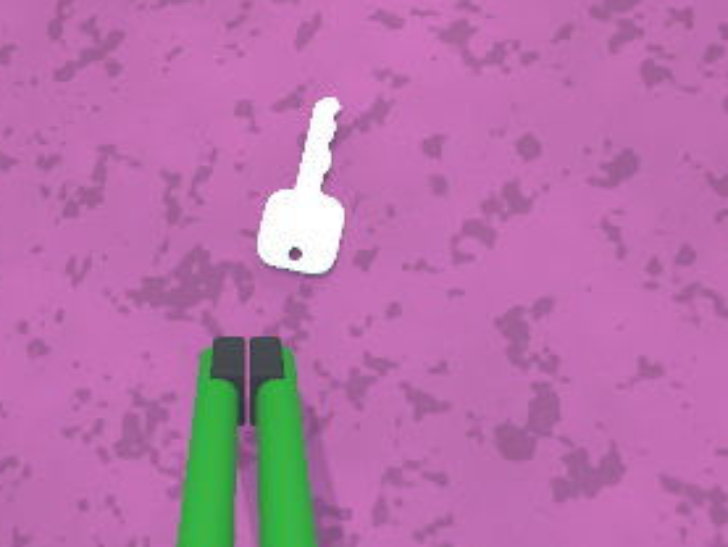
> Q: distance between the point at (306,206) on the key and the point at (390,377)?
approx. 5.3 centimeters
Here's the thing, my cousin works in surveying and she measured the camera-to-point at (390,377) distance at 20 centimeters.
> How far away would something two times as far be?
40 centimeters
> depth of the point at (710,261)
approx. 20.5 centimeters
